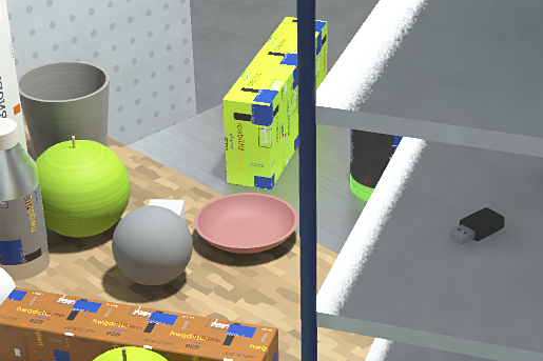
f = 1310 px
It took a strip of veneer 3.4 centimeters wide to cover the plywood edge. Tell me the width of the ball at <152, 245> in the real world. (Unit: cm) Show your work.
Depth ≈ 102.2 cm
Edges: (112, 245), (192, 245)
Size in pixels = 192 - 112 = 80 px
Real size = depth · size in pixels / focal length = 102.2 · 80 / 1310 = 6.2 cm
